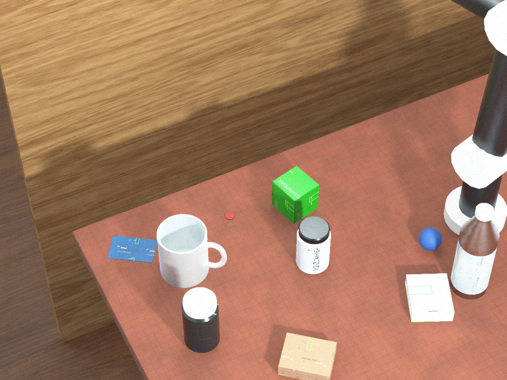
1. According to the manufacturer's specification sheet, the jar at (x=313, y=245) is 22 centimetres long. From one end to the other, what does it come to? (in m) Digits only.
0.22
